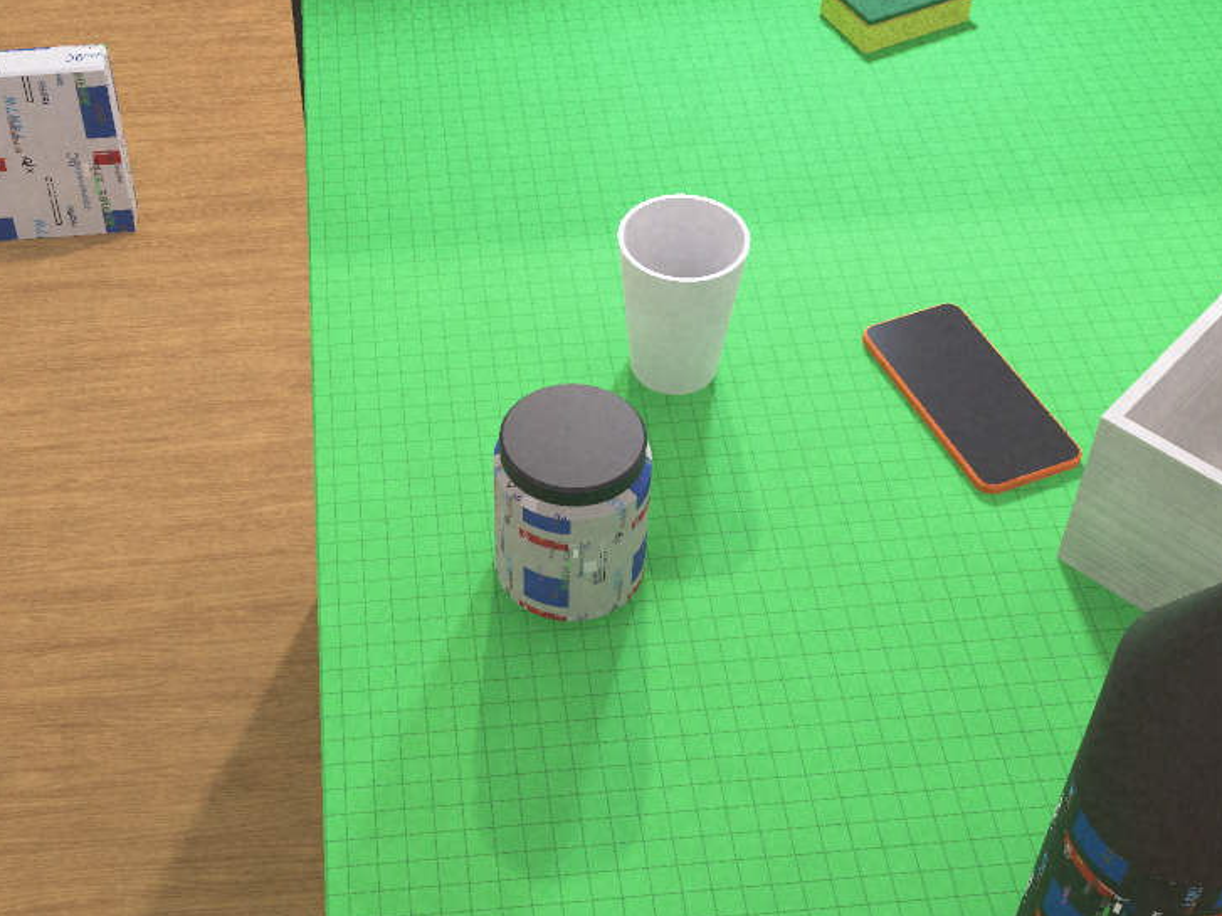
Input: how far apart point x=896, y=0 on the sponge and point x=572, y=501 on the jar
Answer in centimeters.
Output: 62.9 centimeters
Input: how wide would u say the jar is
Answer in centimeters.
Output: 8.2 centimeters
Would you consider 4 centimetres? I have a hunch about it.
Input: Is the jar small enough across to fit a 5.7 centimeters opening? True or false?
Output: false
